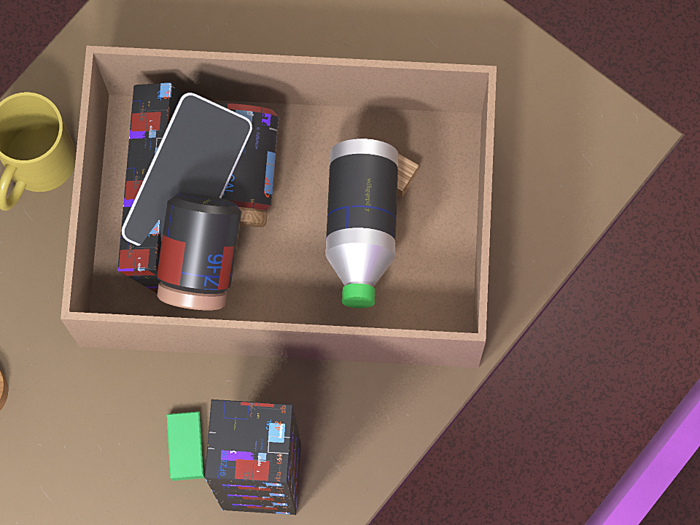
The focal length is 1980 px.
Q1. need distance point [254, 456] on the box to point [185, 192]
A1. 29cm

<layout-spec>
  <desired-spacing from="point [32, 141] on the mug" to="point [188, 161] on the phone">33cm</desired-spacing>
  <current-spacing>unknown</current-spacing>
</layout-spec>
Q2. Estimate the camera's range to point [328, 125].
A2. 194cm

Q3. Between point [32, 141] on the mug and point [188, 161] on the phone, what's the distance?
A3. 21cm

